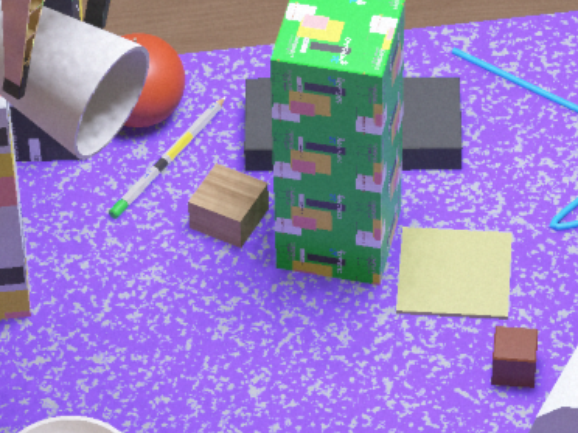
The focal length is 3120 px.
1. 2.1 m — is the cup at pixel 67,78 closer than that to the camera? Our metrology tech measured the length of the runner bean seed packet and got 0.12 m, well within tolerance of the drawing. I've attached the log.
yes
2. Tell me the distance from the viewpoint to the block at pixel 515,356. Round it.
In camera coordinates, the block at pixel 515,356 has a depth of 2 m.
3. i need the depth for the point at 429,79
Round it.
The camera is separated from the point at 429,79 by 2.2 m.
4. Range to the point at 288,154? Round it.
The depth of the point at 288,154 is 2 m.
